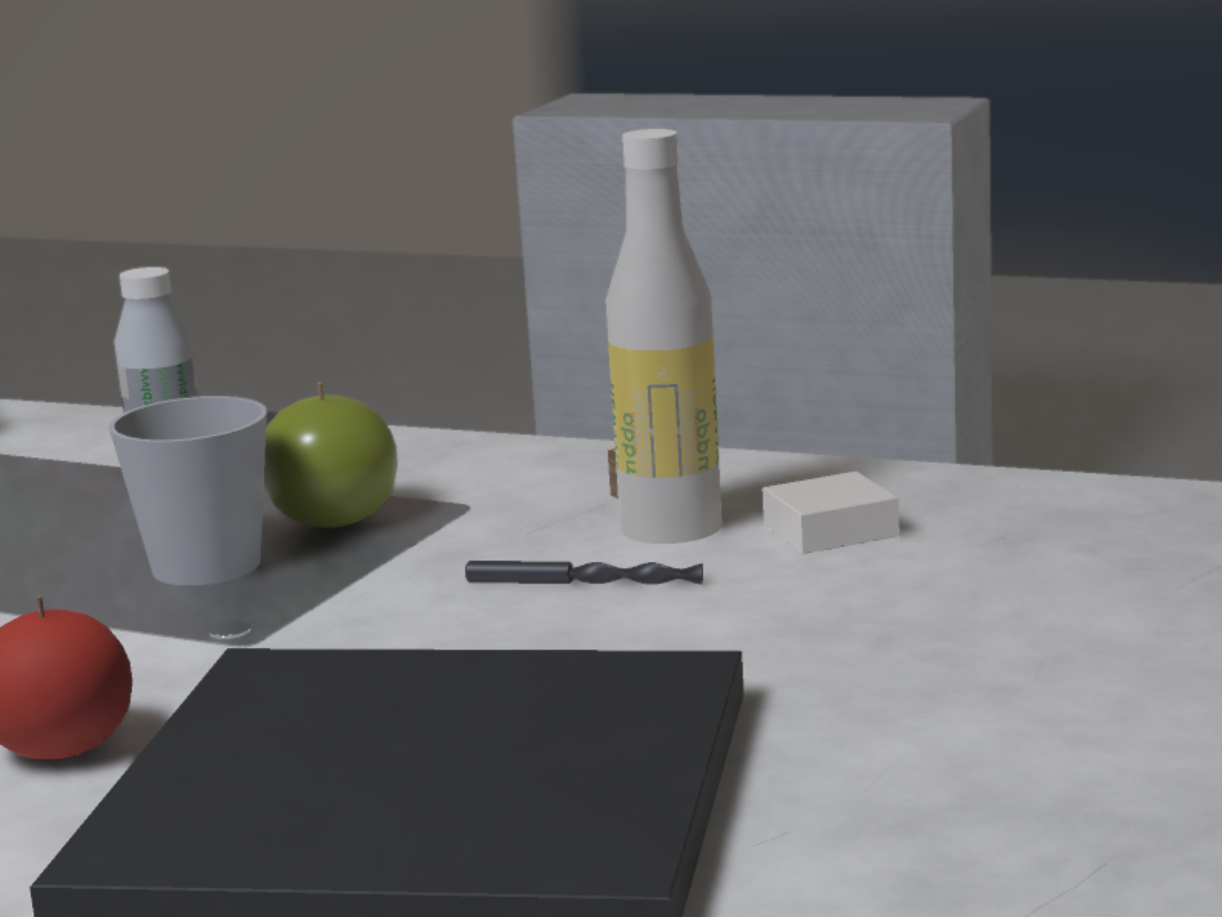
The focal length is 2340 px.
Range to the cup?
Looks like 1.3m.
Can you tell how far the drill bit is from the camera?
I'd estimate 1.3m.
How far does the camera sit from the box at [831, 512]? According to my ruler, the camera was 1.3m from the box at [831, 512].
Depth: 1.3m.
